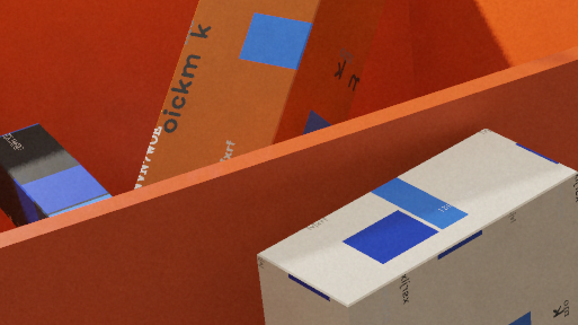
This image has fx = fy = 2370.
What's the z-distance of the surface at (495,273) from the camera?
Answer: 1179mm.
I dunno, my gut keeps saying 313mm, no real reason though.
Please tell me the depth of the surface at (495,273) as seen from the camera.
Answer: 1179mm.
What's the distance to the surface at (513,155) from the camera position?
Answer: 1214mm.
